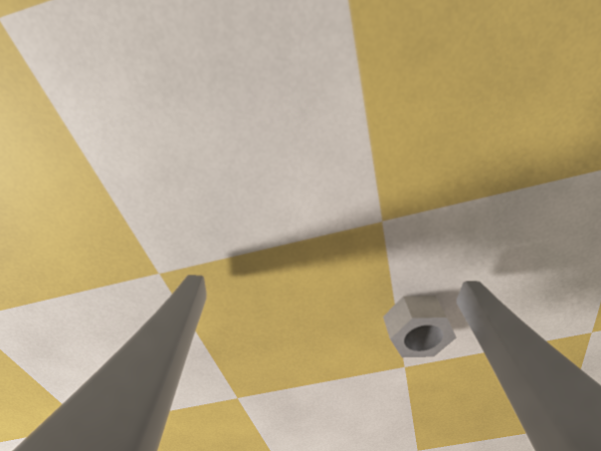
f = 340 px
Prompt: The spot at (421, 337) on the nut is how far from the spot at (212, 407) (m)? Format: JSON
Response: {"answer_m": 0.078}

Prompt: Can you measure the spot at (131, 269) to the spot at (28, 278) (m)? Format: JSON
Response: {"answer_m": 0.027}

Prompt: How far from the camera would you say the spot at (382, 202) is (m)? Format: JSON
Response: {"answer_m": 0.081}

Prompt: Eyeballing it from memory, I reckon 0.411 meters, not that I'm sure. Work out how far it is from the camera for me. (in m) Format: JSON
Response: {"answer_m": 0.081}

